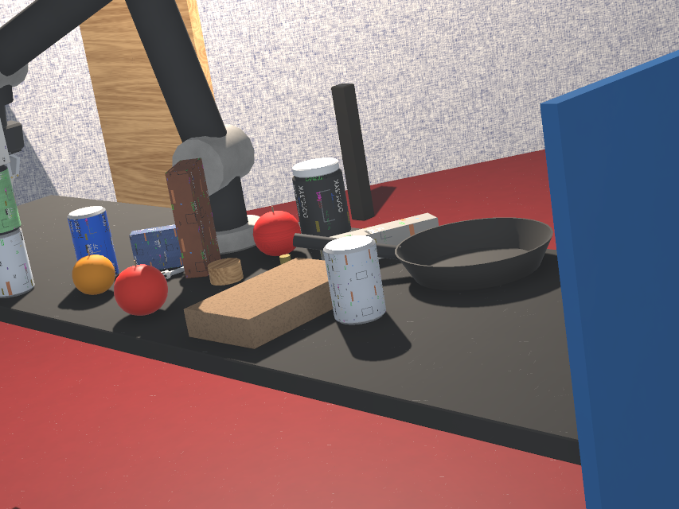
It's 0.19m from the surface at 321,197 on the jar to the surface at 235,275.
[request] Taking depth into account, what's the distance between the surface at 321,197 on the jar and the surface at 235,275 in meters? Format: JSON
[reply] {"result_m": 0.19}
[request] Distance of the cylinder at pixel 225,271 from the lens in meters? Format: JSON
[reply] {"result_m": 1.77}
